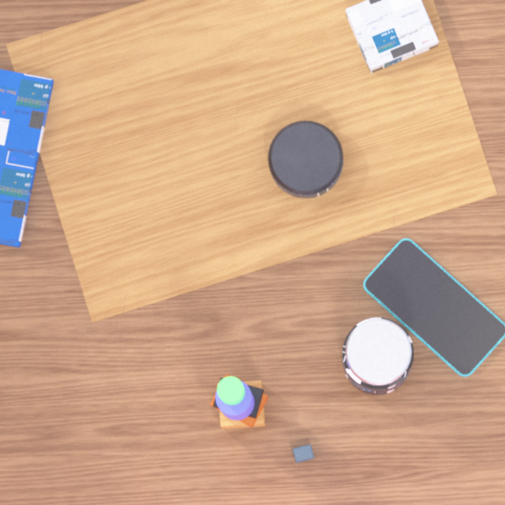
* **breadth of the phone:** 8 centimeters
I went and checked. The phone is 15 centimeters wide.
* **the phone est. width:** 15 centimeters
